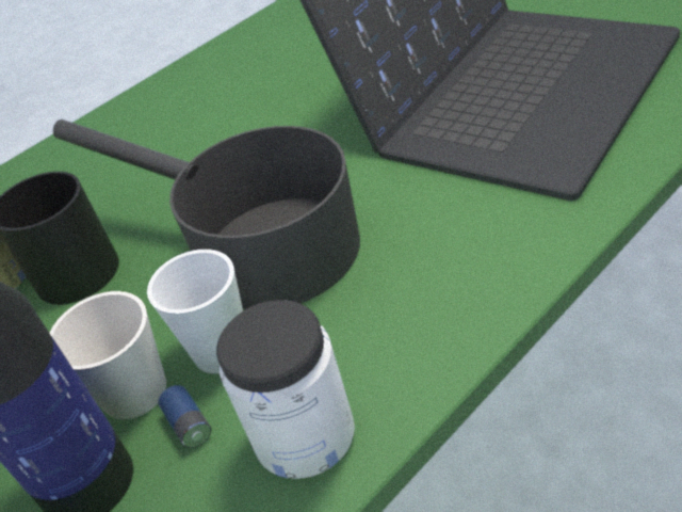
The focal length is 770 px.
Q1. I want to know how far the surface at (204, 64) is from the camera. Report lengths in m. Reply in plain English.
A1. Along the camera's viewing axis, the surface at (204, 64) is 1.128 meters out.

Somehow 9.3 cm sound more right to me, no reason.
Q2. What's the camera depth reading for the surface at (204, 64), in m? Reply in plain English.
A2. The range from the camera to the surface at (204, 64) is 1.128 meters.

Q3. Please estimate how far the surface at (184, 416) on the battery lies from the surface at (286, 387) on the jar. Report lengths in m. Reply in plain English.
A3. The Euclidean distance from the surface at (184, 416) on the battery to the surface at (286, 387) on the jar measures 0.142 meters.

